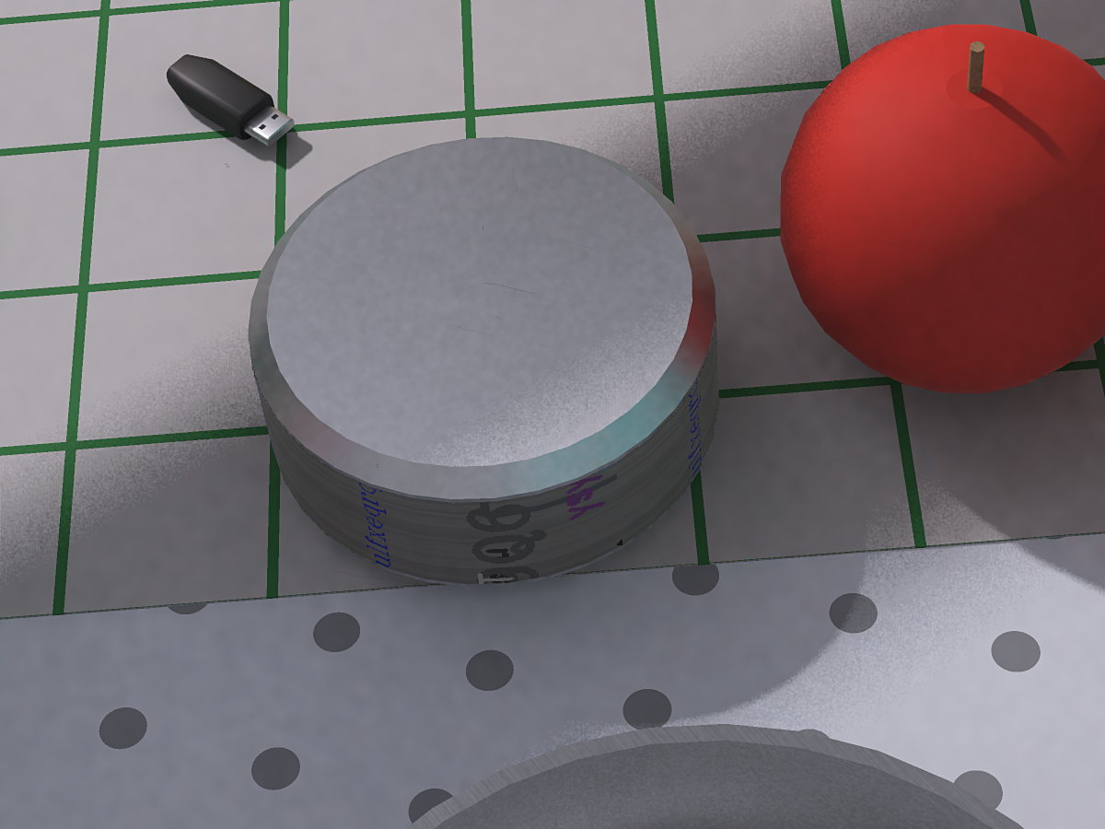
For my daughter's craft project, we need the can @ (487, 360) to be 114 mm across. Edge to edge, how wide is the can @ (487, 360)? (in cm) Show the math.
Depth ~ 48.8 cm
Opposite edges: (253, 372), (717, 352)
Size in pixels = sqrt((717 - 253)**2 + (372 - 352)**2) = 464 px
Focal length ~ 2730 px
Real size = depth * size in pixels / focal length = 48.8 * 464 / 2730 = 8.3 cm
